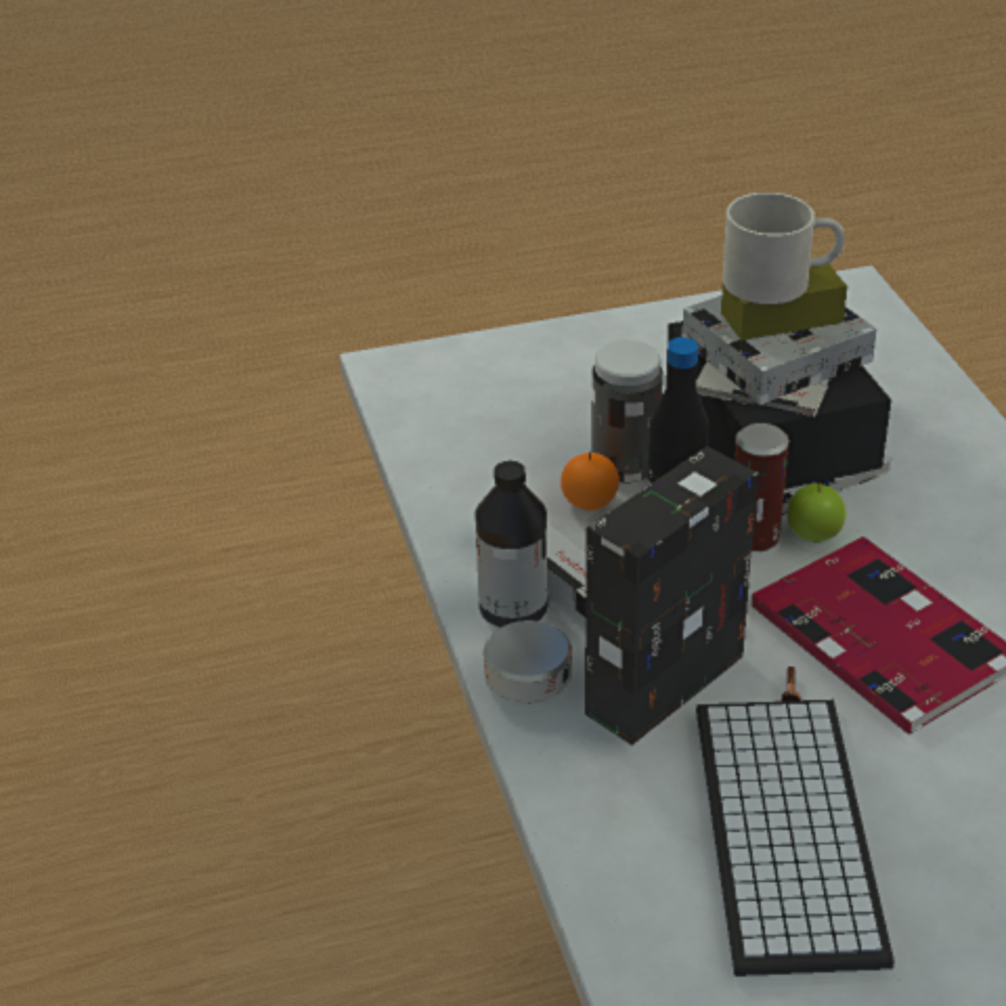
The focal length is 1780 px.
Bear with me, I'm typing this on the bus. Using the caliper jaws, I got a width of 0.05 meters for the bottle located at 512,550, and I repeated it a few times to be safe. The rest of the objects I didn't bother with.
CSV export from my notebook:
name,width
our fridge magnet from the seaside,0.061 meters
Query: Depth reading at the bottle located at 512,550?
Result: 1.28 meters from the camera.
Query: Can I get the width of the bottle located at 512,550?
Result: The stated value is 0.05 meters.
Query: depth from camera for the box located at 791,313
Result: 1.42 meters.
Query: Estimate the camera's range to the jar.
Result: Depth: 1.42 meters.
